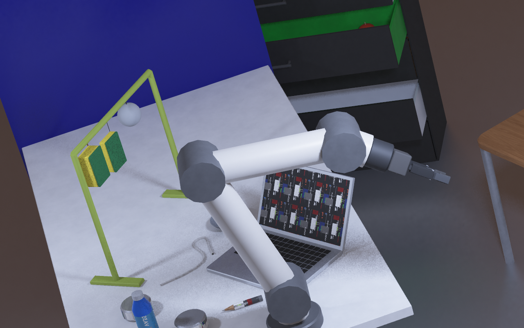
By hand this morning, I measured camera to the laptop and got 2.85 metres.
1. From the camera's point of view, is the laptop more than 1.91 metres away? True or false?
True.
